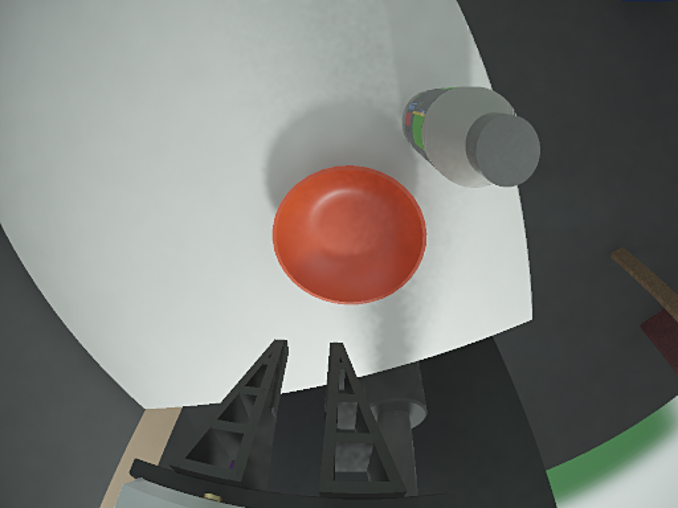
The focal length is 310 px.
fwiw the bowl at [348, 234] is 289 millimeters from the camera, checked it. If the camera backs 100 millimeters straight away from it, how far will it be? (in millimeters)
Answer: It works out to 389 millimeters.
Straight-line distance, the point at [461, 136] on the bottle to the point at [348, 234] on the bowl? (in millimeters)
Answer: It comes to 166 millimeters.
